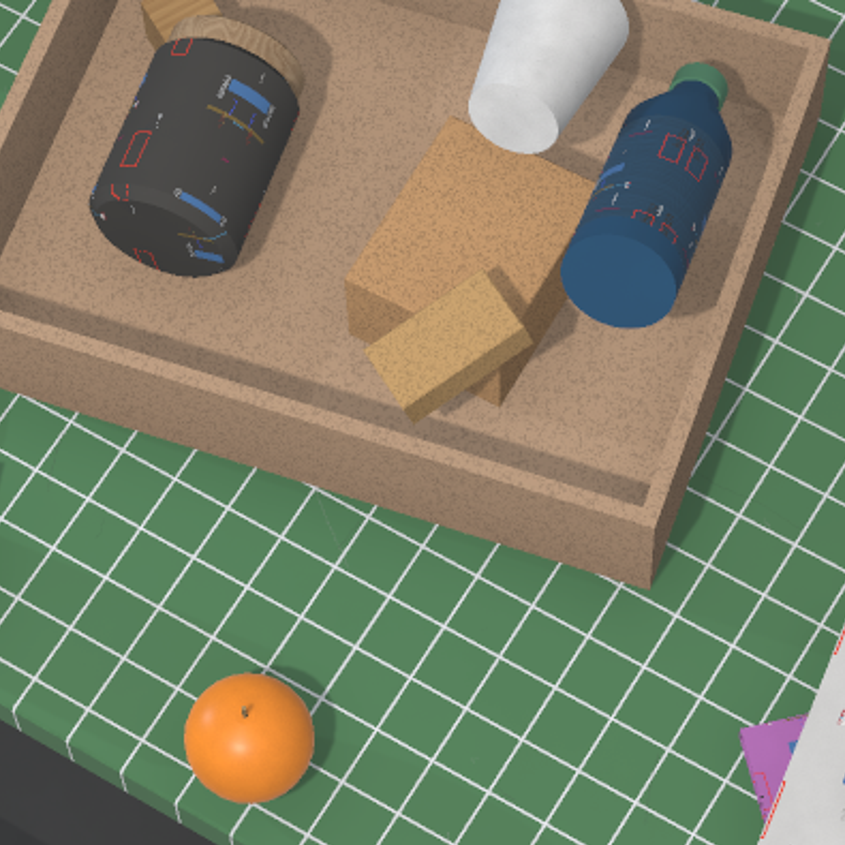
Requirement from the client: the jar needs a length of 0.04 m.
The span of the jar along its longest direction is 0.14 m.
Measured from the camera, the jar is 1.84 m away.
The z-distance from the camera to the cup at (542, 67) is 1.82 m.
